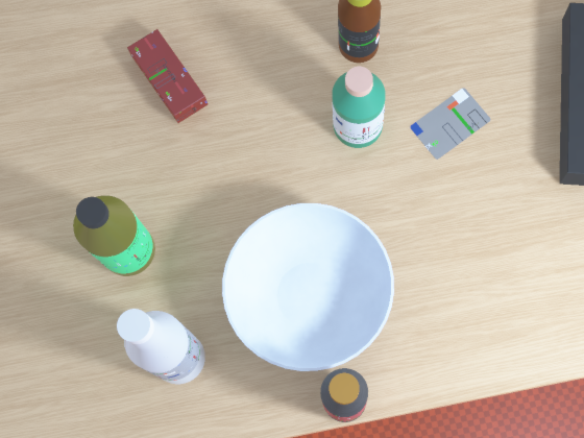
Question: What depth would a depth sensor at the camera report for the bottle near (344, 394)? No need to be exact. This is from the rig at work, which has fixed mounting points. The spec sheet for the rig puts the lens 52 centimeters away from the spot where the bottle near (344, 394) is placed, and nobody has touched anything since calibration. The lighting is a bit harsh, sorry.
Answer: The camera is 52 centimeters from the bottle near (344, 394).

